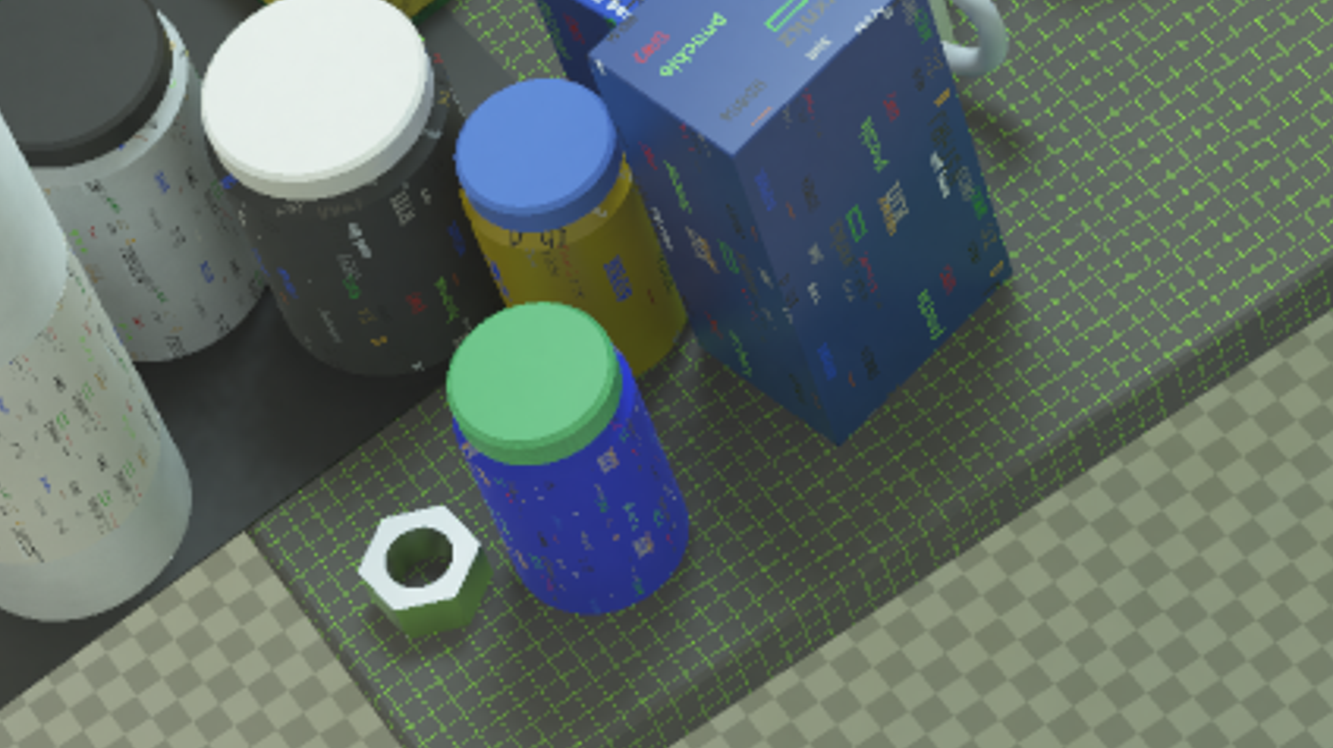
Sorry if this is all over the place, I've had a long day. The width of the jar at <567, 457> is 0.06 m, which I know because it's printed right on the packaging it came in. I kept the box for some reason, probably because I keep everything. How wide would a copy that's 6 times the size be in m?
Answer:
0.36
